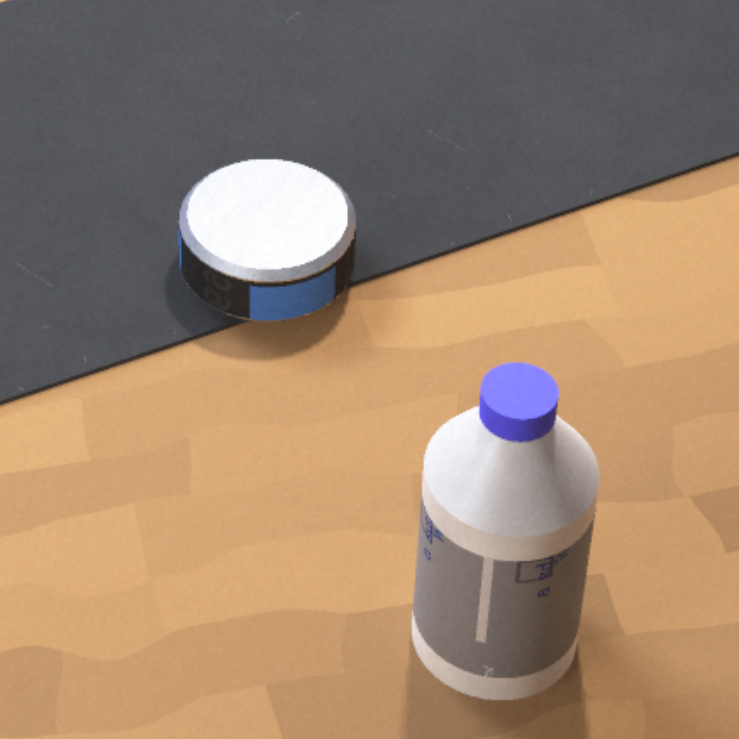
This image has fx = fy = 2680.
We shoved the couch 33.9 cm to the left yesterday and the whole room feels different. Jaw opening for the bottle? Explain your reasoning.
Depth ≈ 106.7 cm
Opposite edges: (418, 524), (591, 538)
Size in pixels = √((591 − 418)² + (538 − 524)²) = 174 px
Physical size = depth × size in pixels / focal length = 106.7 × 174 / 2680 = 6.9 cm
